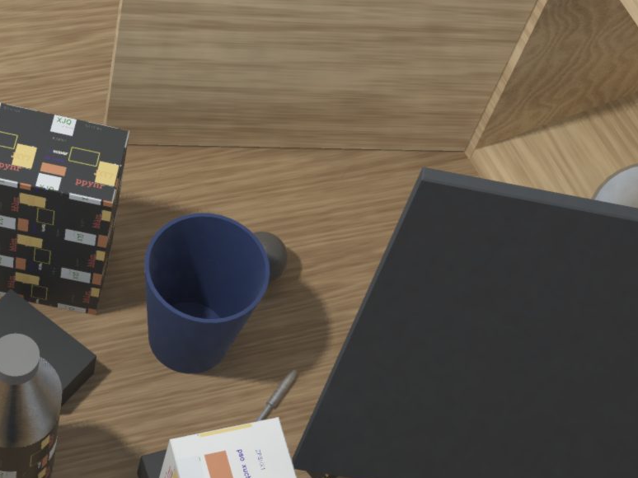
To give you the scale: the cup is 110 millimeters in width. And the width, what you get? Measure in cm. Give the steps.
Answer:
Actual span = 11.0 cm (your figure)
No estimate is needed, so the answer is 11.0 cm.
